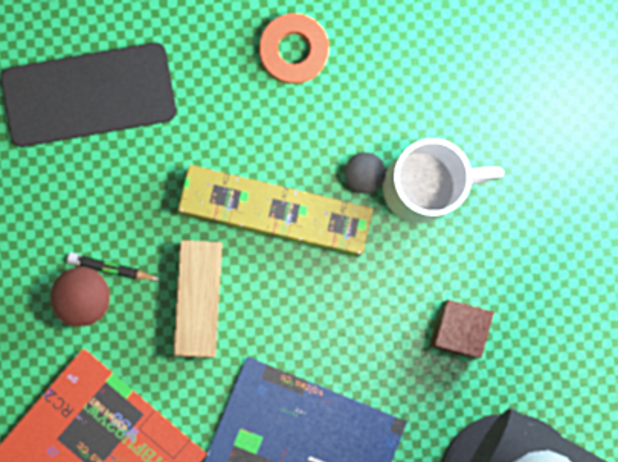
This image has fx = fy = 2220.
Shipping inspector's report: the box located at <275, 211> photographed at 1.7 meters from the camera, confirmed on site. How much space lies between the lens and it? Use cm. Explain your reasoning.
Distance from the camera ~ 170.0 cm, as given
Answer: 170.0 cm
